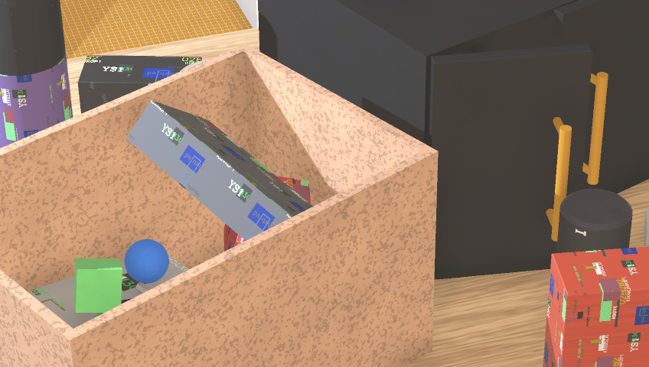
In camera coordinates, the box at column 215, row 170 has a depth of 1.4 metres.
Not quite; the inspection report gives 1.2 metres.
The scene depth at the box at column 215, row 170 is 1.2 metres.
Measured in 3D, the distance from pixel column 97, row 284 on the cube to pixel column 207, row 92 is 0.2 metres.
